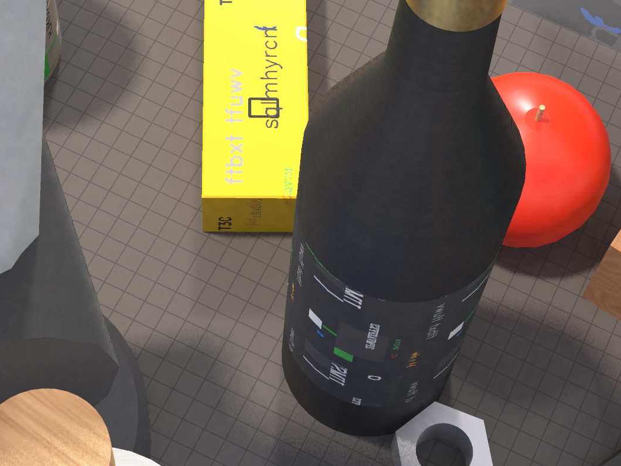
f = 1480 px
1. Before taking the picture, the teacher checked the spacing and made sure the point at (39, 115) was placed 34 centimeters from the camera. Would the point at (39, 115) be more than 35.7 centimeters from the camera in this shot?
No
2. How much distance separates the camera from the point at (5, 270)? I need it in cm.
It's 37.8 centimeters away.
